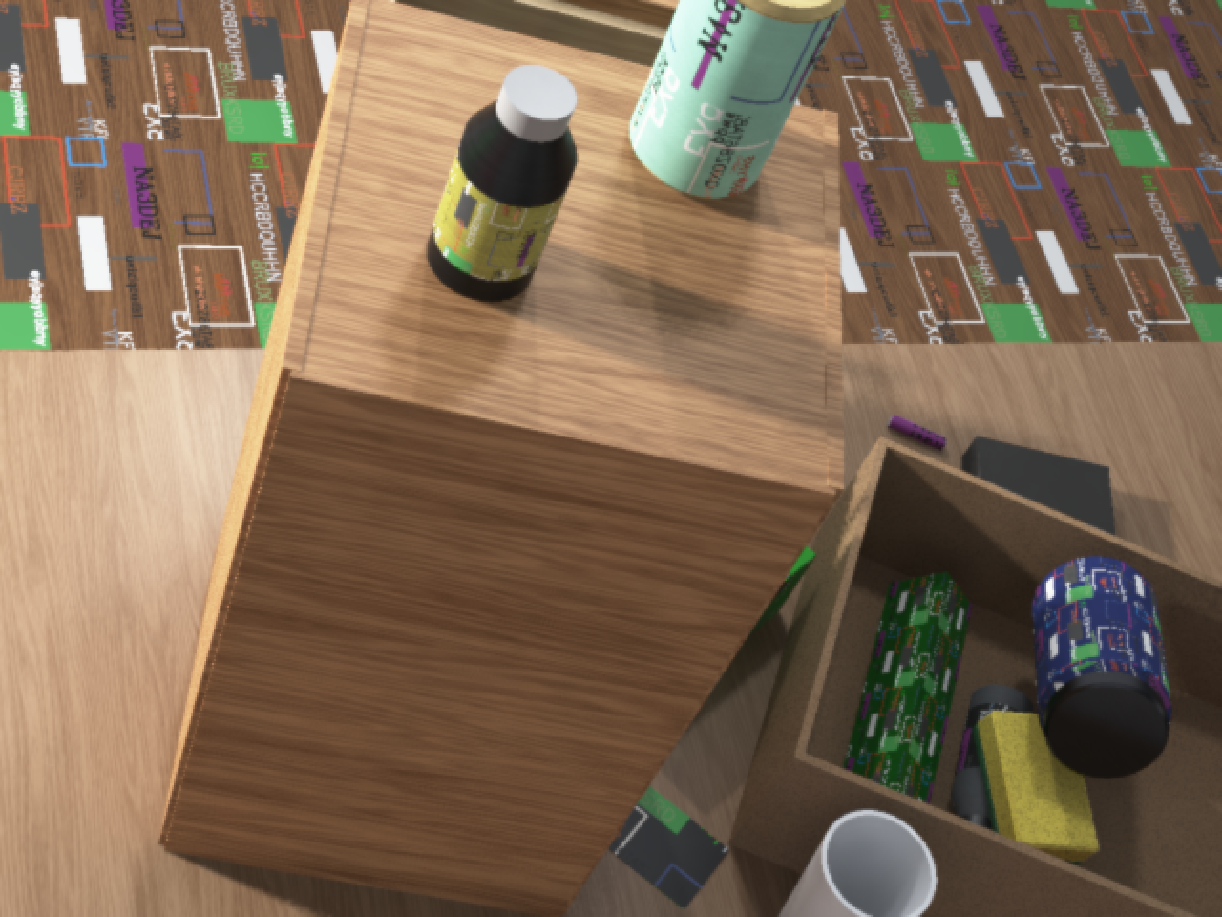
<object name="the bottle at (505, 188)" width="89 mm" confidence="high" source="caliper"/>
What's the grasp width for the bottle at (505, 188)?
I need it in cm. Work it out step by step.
True span = 8.9 cm (given)
There's nothing to calculate: the width is 8.9 cm.
